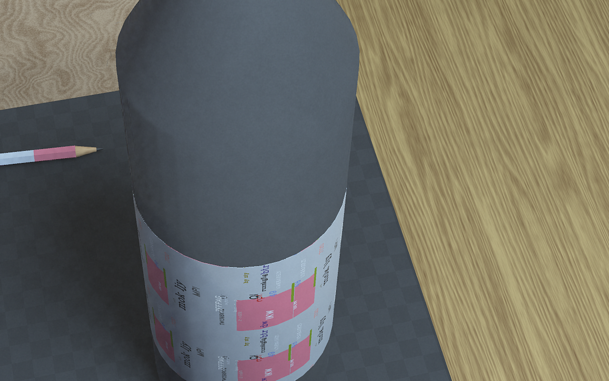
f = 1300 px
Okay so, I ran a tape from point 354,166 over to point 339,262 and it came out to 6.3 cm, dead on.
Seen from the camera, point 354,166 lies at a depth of 72.6 cm.
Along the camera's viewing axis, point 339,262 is 69 cm out.
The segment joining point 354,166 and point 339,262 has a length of 6.3 cm.
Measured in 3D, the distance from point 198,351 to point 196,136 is 15.8 cm.
